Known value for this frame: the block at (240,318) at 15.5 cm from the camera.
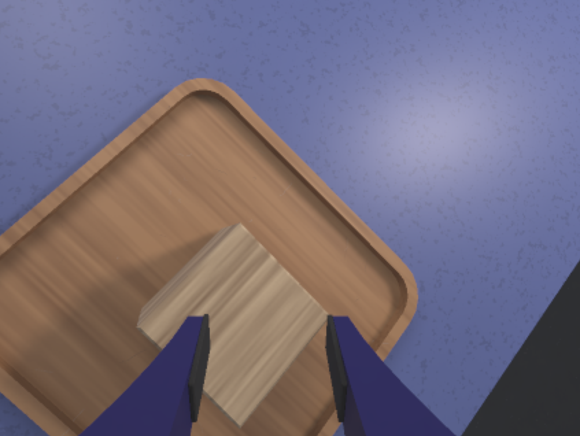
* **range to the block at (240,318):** 15.5 cm
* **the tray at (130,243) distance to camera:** 19.3 cm
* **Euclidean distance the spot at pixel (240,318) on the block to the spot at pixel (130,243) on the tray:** 7.4 cm
